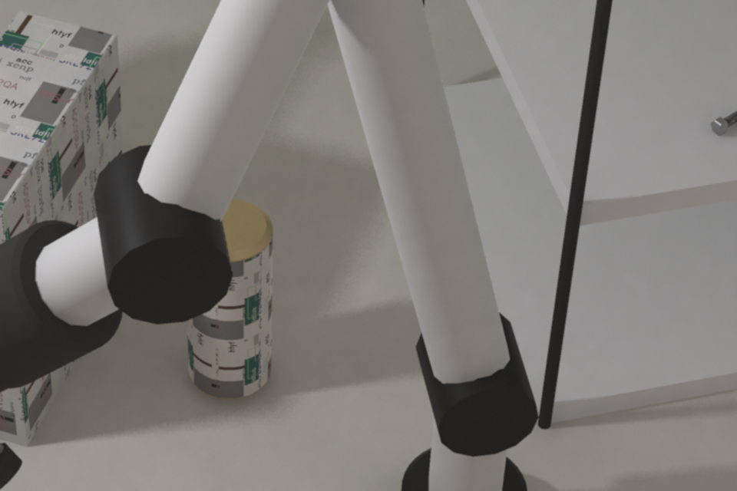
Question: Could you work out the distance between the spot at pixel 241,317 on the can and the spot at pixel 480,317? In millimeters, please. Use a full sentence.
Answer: In the real scene, the spot at pixel 241,317 on the can and the spot at pixel 480,317 are separated by 215mm, point to point.

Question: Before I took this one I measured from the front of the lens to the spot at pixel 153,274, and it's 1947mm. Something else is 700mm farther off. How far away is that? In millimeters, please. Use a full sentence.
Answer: Going by the figure you gave, it's 2647mm.

